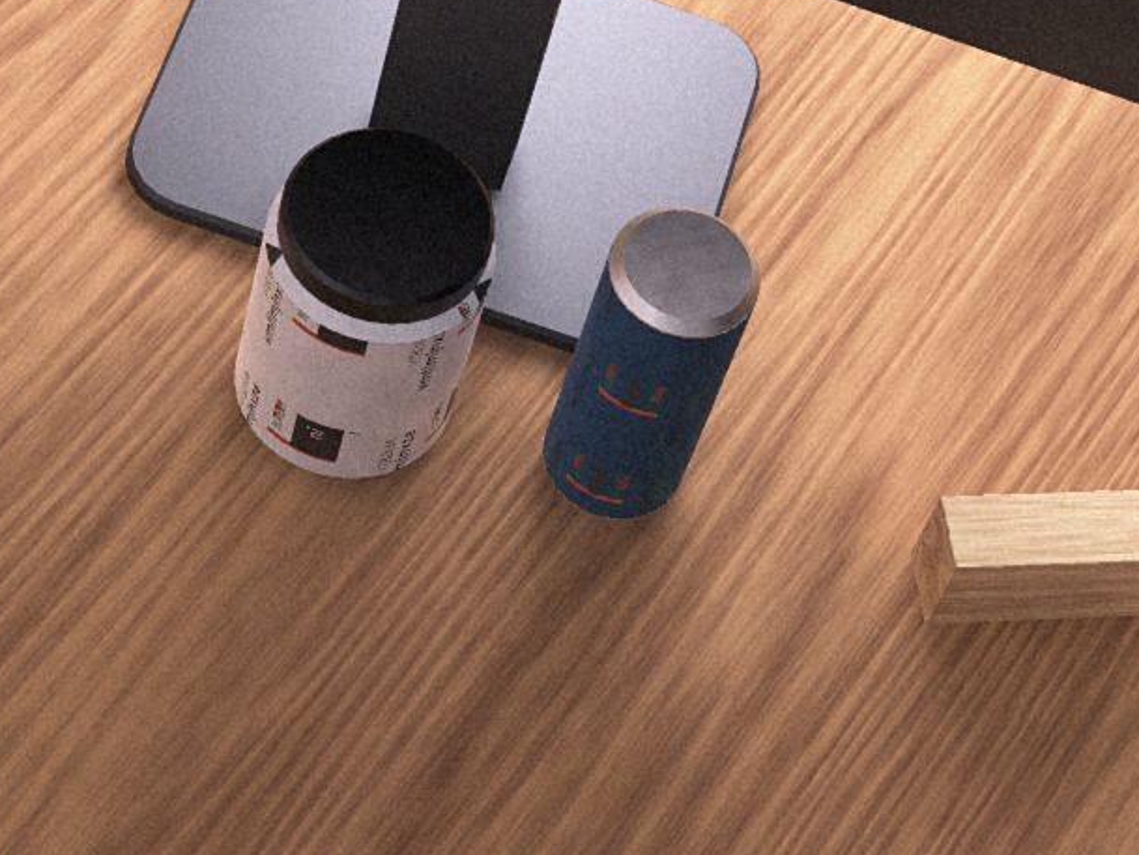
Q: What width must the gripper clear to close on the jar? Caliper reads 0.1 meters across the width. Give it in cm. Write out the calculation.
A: Actual size ≈ 10.0 cm (as stated)
Answer: 10.0 cm
